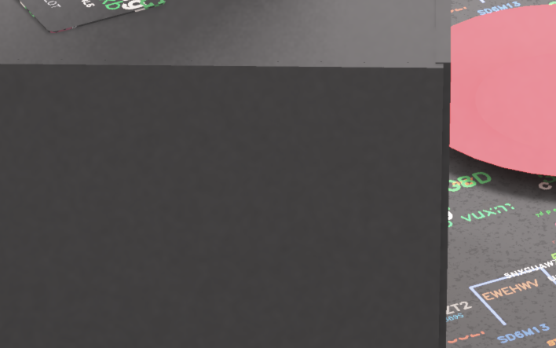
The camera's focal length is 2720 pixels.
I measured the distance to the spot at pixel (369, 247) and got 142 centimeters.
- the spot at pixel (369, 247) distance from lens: 142 centimeters
